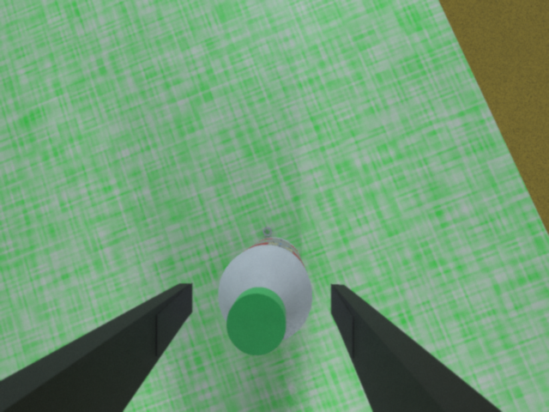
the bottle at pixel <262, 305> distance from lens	12.4 cm.
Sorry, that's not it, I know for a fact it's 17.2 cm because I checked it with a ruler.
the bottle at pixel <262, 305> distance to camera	17.2 cm.
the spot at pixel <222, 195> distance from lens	41.3 cm.
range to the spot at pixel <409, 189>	39.9 cm.
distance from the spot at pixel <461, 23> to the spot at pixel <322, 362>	192.8 cm.
